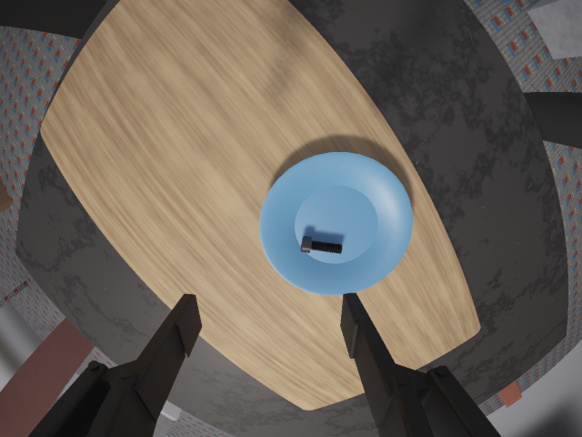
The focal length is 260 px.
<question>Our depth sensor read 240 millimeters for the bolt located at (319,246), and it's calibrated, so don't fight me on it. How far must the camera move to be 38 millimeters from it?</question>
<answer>202 millimeters.</answer>
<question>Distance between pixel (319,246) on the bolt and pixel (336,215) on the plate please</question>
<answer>34 millimeters.</answer>
